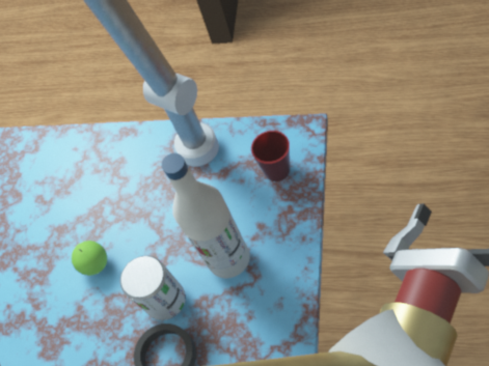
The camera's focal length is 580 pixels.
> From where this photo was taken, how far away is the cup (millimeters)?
1036 millimetres
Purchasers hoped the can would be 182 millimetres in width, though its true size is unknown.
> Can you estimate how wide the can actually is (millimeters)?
69 millimetres
